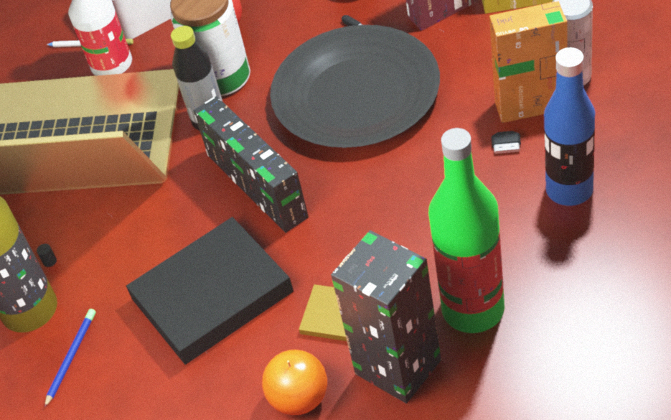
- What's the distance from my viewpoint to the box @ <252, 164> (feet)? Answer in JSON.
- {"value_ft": 5.3}
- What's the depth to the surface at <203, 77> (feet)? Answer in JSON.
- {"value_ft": 5.6}
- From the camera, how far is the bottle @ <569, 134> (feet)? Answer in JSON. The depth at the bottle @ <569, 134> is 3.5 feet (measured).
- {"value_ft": 3.5}
